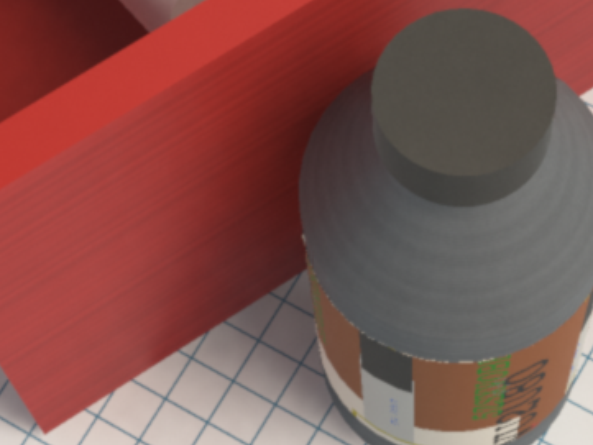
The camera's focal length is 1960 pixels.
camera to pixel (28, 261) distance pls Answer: About 360 millimetres.
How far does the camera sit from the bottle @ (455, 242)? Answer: About 332 millimetres.
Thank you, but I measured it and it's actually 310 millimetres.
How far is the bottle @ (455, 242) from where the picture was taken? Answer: 310 millimetres.
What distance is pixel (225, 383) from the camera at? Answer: About 412 millimetres.
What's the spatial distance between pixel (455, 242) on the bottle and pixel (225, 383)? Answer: About 114 millimetres.
